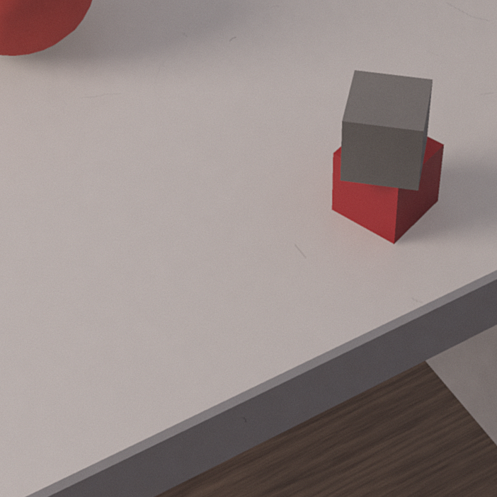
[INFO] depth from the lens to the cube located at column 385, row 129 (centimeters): 38.7
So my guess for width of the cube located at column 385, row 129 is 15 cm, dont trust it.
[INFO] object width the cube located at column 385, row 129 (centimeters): 2.7
